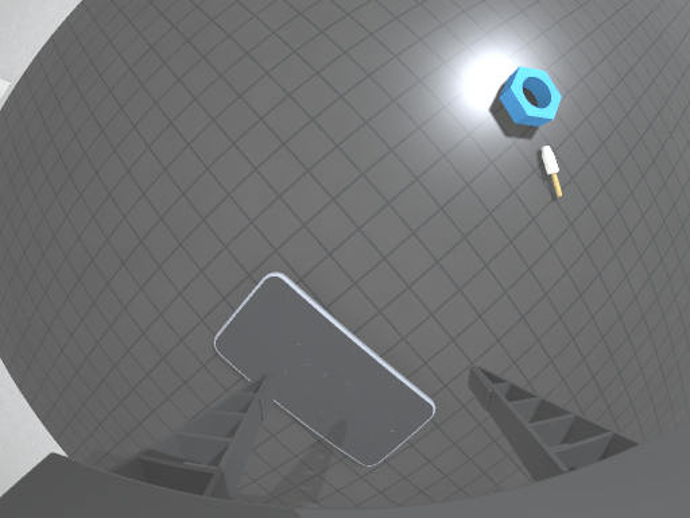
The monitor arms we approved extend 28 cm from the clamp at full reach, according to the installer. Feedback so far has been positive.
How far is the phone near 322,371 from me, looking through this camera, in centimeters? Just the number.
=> 22
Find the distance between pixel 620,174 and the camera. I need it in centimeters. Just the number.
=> 21.2
